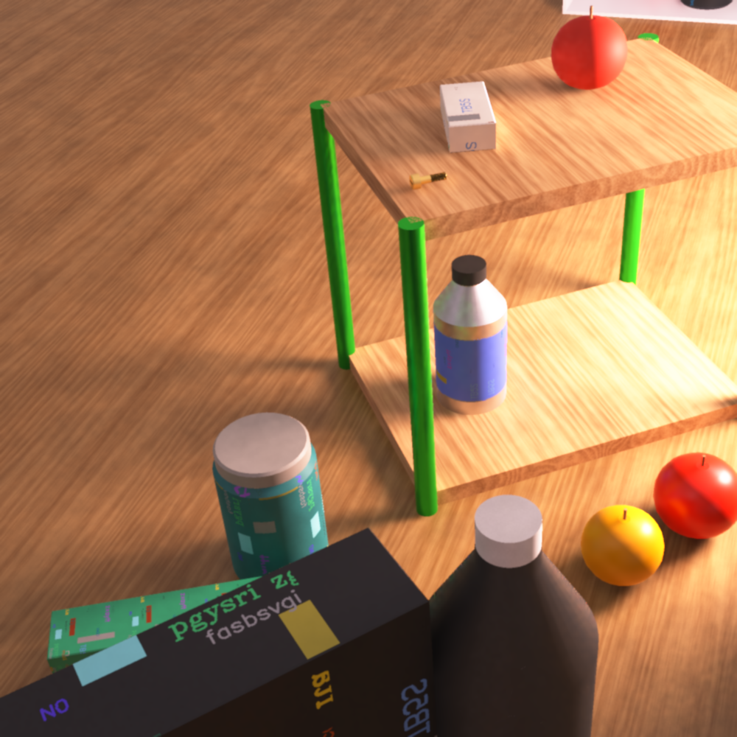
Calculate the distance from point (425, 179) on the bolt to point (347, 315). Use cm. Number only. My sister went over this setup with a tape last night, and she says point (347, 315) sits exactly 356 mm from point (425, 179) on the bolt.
35.6
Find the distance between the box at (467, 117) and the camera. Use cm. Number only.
106.6
